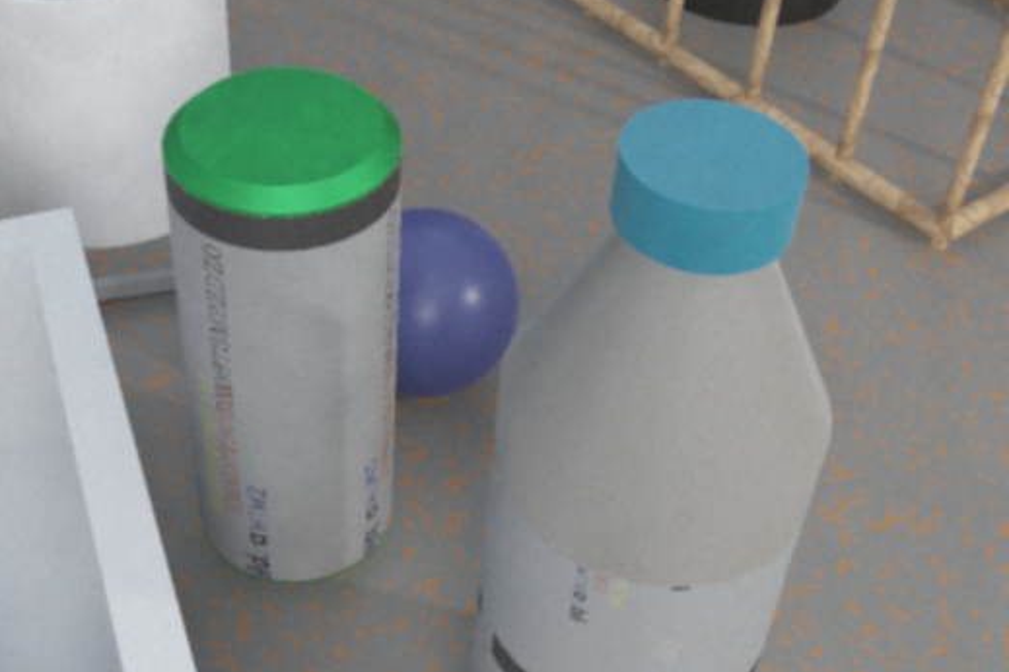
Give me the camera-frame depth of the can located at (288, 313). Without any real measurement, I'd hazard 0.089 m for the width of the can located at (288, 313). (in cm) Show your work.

Actual size ≈ 5.0 cm
Edge pixels: (179, 324), (395, 324)
Size in pixels = 395 - 179 = 216 px
Focal length ≈ 1410 px
Depth = focal length × actual size / size in pixels = 1410 × 5.0 / 216 = 32.6 cm
